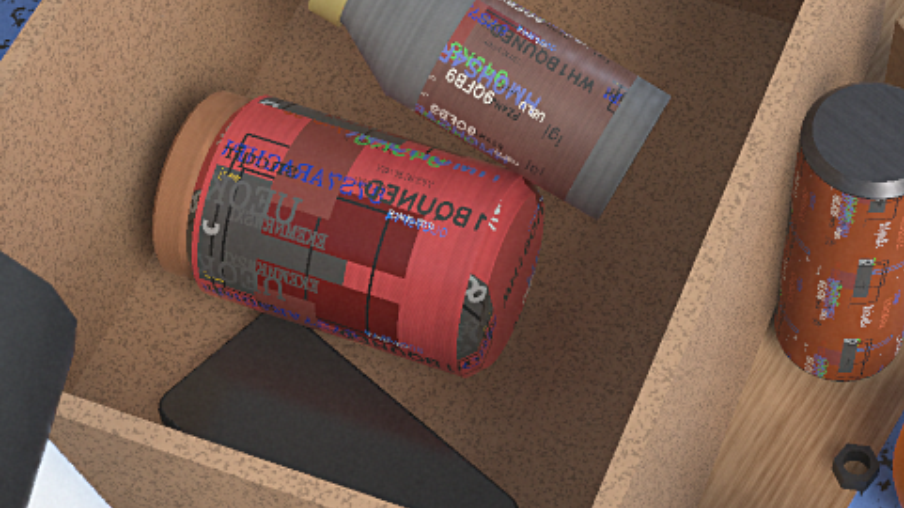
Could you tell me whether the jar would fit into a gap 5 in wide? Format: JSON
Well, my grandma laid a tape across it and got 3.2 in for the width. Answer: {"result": true}
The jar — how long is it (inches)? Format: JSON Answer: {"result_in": 5.9}
